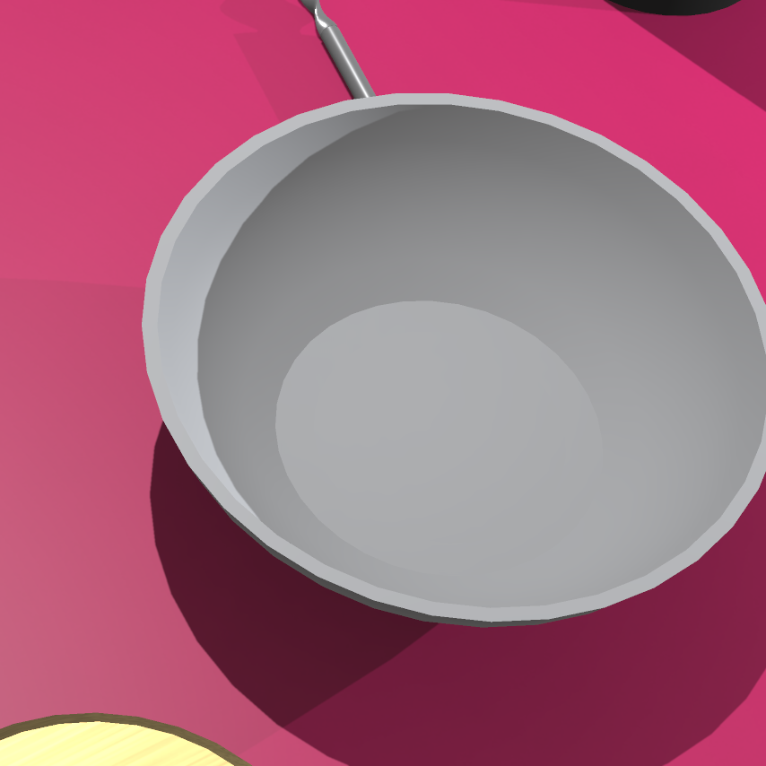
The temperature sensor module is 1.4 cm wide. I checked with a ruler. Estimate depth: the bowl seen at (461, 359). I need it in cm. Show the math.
True size ≈ 12.8 cm
Edges: (162, 235), (759, 485)
Size in pixels = √((759 − 162)² + (485 − 235)²) = 647 px
Focal length ≈ 3030 px
Distance = focal length × true size ÷ size in pixels = 3030 × 12.8 ÷ 647 = 59.9 cm
